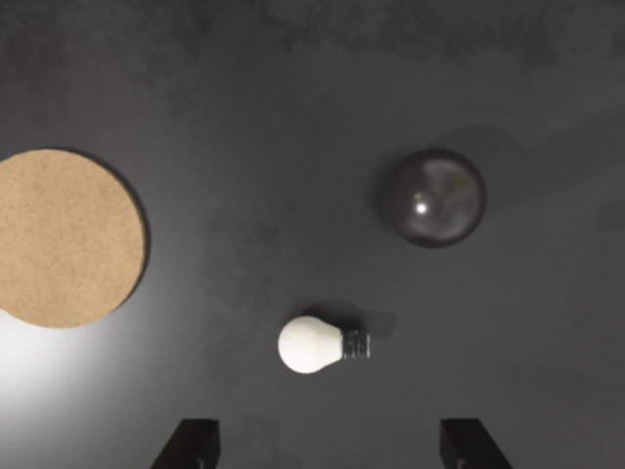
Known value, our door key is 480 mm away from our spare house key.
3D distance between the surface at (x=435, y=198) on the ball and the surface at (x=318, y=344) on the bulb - 85 mm
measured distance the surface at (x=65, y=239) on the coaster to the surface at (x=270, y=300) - 106 mm
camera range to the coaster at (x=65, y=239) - 238 mm
